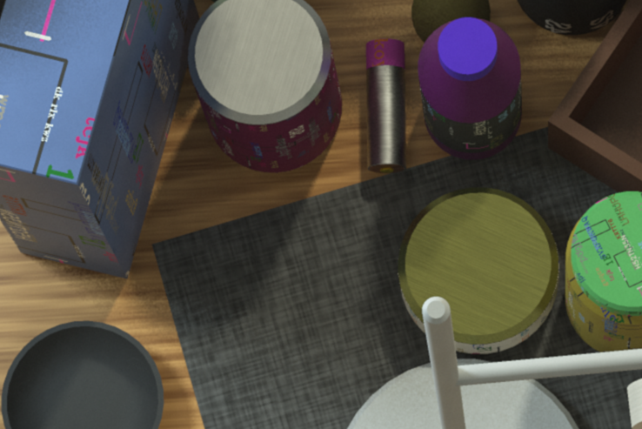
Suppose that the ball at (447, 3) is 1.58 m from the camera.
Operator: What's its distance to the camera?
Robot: 1.58 m
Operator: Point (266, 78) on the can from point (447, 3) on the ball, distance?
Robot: 0.1 m
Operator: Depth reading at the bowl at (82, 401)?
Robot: 1.58 m
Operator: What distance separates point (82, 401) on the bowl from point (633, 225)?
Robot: 0.26 m
